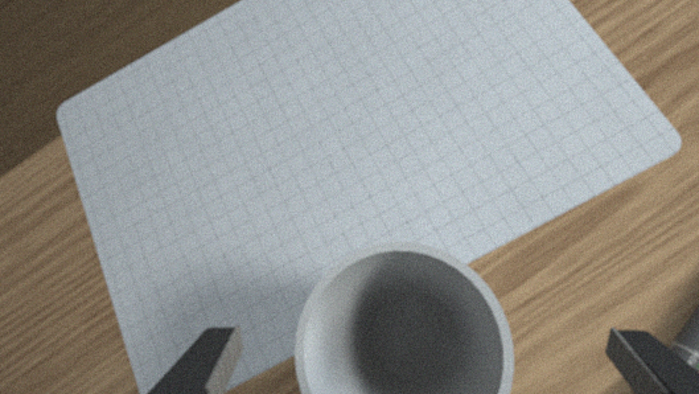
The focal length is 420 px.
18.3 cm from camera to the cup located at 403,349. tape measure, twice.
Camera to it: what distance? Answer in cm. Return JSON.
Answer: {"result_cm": 18.3}
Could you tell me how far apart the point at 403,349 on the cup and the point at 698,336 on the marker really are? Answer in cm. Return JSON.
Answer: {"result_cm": 11.3}
